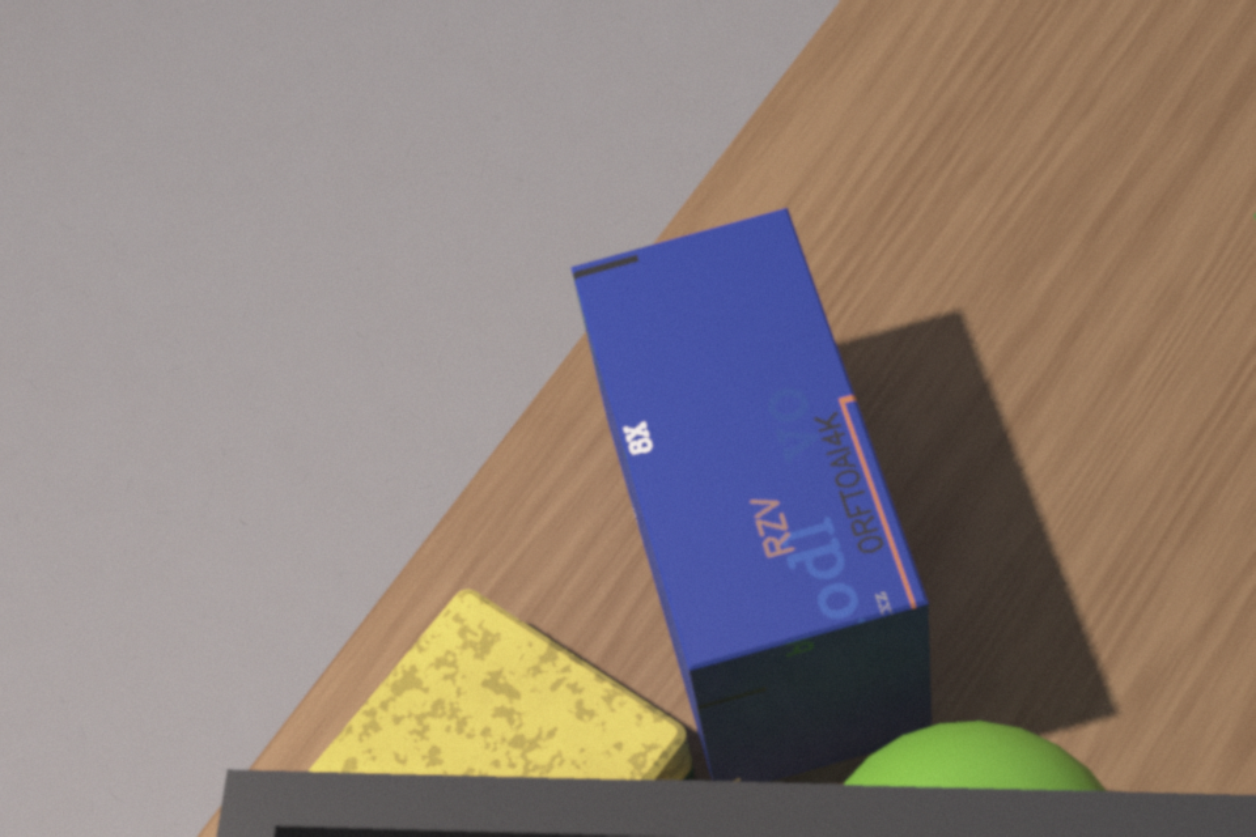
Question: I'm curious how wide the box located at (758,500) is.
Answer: 6 cm or so.

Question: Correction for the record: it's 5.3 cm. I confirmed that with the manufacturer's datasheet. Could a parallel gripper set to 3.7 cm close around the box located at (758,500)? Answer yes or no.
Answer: No.

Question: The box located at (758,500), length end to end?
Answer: 12.4 cm end to end.

